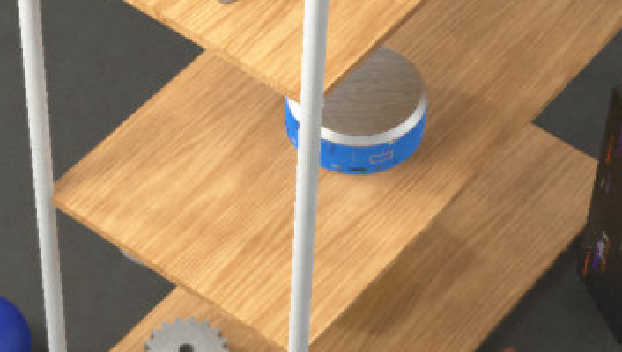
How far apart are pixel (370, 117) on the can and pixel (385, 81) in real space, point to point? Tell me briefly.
Straight line: 3 cm.

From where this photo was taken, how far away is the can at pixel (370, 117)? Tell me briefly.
Roughly 131.9 cm from the viewpoint.

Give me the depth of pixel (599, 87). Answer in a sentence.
The camera is 168.9 cm from pixel (599, 87).

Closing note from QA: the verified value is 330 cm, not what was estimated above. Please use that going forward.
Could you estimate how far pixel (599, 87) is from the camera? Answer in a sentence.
The answer is 330 cm.

